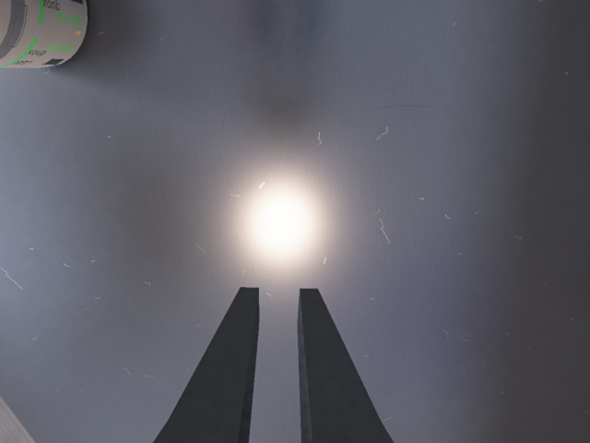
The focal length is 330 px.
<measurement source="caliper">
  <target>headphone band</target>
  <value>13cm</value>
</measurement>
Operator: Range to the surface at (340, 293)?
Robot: 29.4cm from the camera.
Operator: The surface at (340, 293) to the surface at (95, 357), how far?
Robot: The distance is about 24.5cm.
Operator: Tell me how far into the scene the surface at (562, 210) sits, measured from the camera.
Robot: About 26.5cm.
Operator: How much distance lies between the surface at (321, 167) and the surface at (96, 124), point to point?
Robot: The distance is about 16cm.
